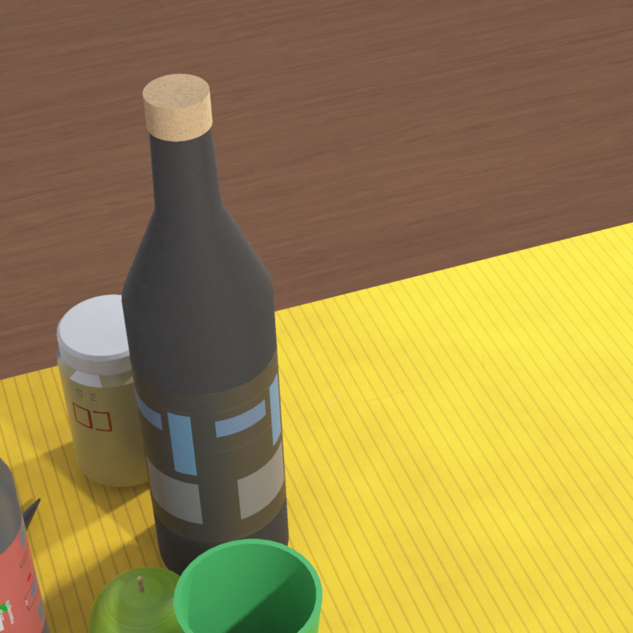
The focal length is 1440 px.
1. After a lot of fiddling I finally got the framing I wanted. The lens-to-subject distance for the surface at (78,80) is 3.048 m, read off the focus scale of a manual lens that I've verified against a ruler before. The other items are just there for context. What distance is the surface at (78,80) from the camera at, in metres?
That's given as 3.048 m.
